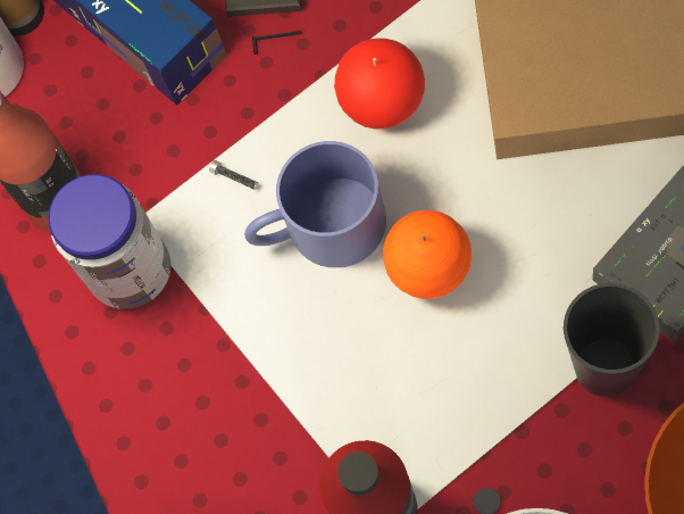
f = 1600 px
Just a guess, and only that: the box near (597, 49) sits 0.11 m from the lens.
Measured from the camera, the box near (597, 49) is 1.39 m away.
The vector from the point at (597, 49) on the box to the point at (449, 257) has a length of 0.23 m.
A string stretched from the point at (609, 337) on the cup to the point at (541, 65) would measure 0.24 m.
